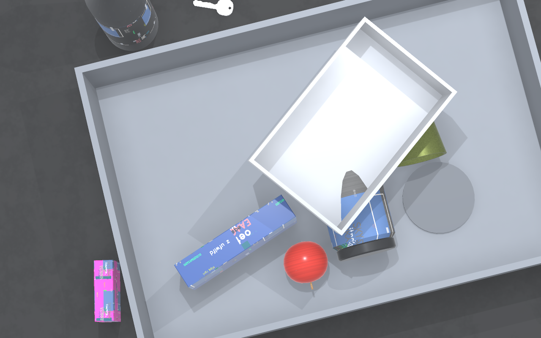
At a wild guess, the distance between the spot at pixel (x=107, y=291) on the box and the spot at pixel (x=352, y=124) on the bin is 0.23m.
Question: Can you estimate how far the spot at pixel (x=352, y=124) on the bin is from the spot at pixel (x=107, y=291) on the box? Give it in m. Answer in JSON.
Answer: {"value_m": 0.4}

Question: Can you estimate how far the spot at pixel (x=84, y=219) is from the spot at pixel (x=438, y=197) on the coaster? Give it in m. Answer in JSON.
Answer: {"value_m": 0.49}

